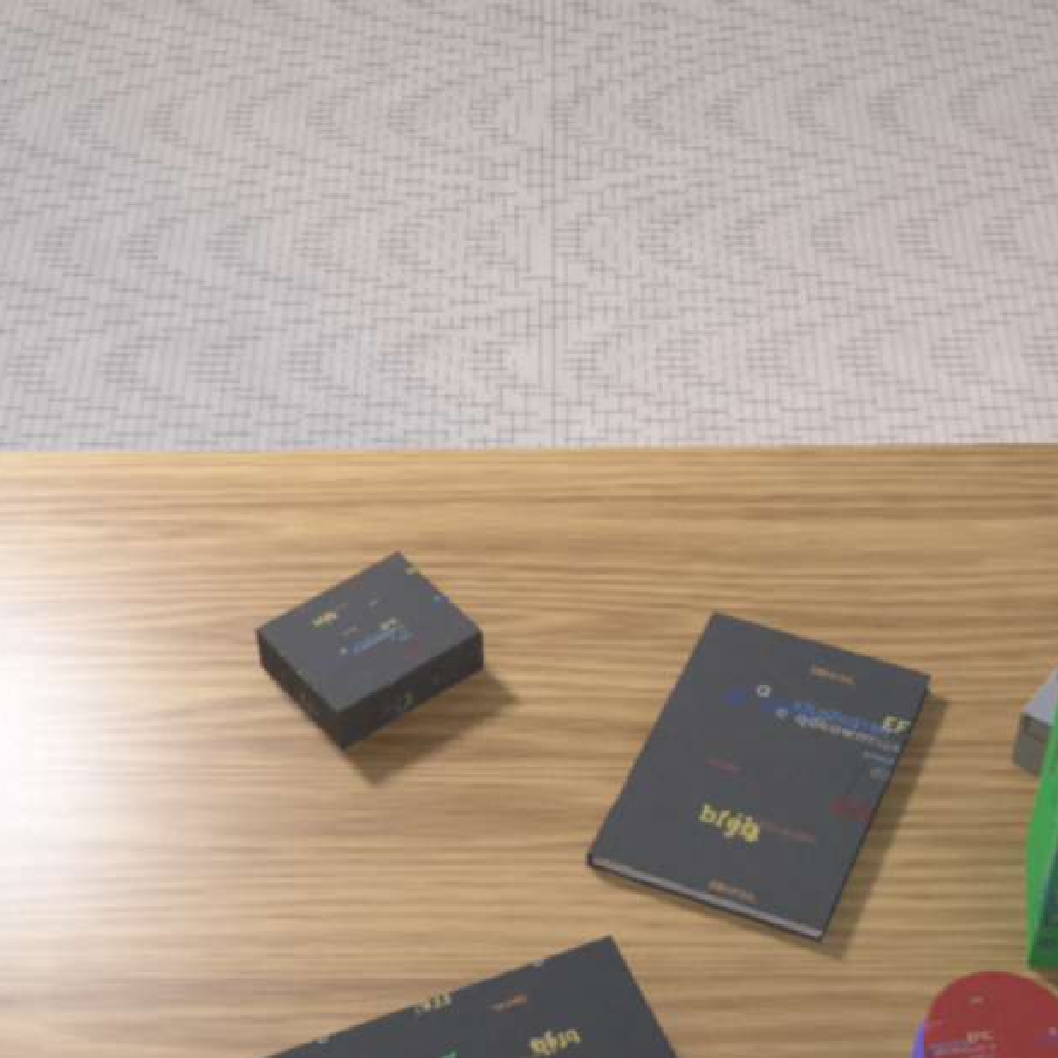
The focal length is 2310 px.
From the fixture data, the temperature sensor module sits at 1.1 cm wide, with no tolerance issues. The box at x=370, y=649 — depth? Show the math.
True span ≈ 9.5 cm
Endpoints: (290, 694), (451, 601)
Apparent span = √((451 - 290)² + (694 - 601)²) = 186 px
Depth = focal length · true span / apparent span = 2310 · 9.5 / 186 = 118.0 cm
